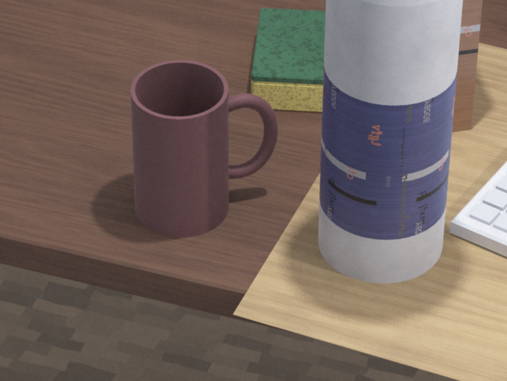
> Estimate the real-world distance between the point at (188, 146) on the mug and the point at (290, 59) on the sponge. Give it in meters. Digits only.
0.19
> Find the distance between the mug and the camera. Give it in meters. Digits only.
1.45
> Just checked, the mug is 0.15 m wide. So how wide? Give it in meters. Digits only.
0.15
